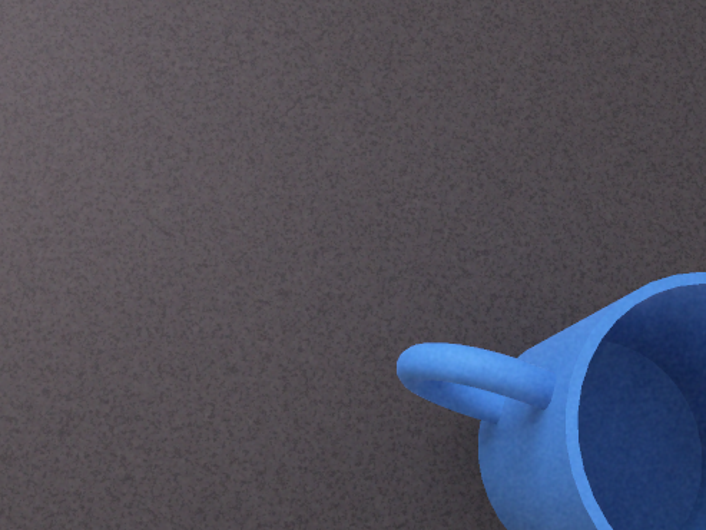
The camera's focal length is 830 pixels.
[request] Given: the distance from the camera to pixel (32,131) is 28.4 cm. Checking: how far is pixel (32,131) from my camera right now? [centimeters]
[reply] 28.4 cm.
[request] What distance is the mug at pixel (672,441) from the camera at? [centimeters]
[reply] 27.3 cm.
